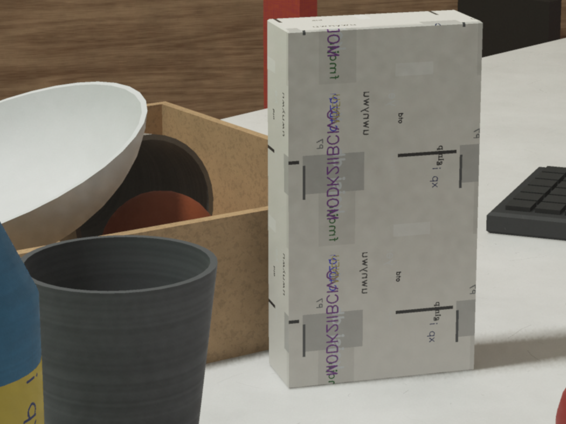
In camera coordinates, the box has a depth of 90 cm.
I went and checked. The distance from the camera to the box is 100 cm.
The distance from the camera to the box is 100 cm.
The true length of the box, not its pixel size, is 20 cm.
